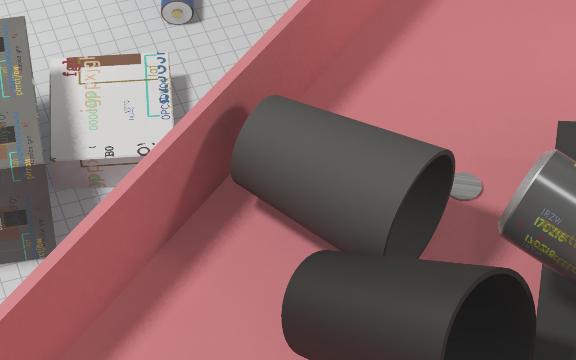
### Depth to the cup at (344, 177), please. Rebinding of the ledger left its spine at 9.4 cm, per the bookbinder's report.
95.1 cm

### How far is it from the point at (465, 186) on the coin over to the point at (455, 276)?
17.9 cm

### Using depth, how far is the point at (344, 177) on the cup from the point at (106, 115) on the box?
17.1 cm

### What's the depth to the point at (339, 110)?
108.2 cm

